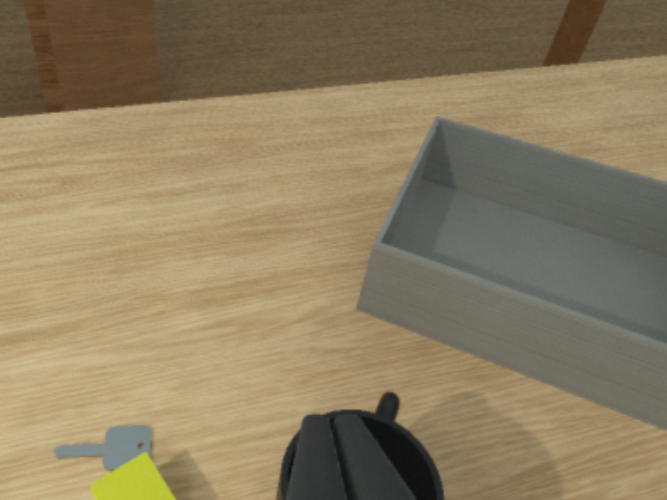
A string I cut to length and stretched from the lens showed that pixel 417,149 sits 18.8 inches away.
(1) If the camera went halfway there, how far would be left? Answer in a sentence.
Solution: That comes to 9.4 inches.
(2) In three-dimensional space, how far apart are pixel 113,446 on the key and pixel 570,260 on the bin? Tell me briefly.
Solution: Straight line: 11.8 inches.
